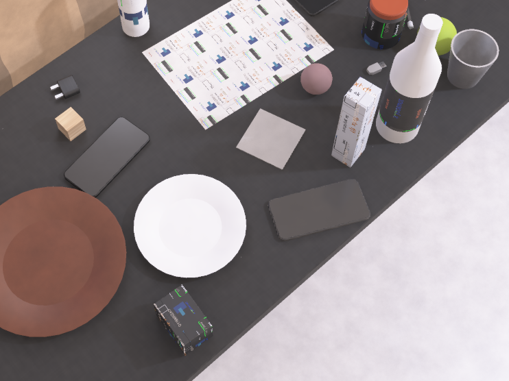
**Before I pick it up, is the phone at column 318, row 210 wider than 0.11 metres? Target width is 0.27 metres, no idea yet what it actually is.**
Nope

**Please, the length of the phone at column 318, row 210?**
0.16 metres

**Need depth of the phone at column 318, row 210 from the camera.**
1.41 metres

